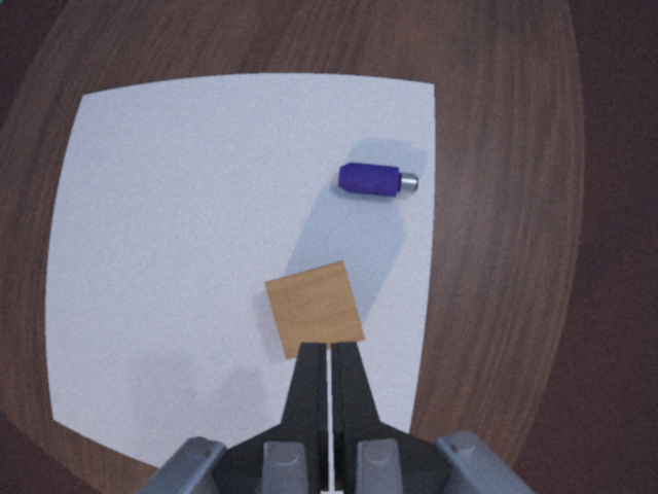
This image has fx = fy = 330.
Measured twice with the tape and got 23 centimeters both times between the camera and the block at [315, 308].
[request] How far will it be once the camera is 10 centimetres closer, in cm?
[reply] 13 centimetres
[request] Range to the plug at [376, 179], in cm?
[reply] ~26.8 centimetres
